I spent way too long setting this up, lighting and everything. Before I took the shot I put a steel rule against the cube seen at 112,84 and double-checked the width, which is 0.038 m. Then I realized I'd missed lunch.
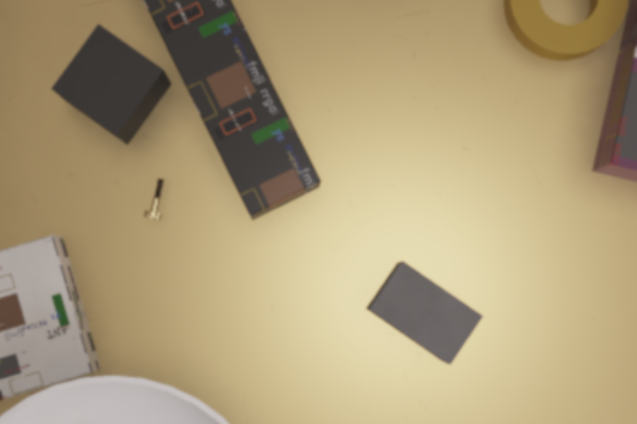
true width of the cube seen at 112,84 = 0.038 m
